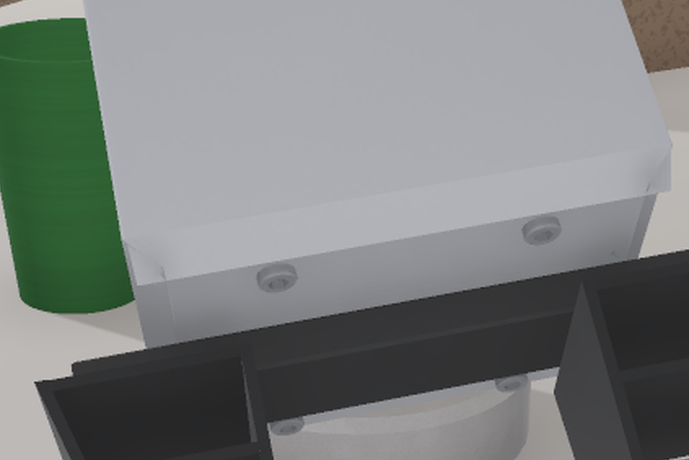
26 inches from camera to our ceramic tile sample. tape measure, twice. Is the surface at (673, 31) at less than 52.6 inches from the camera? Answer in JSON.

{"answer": true}

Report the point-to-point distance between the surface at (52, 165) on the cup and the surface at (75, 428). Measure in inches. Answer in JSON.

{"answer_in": 19.2}

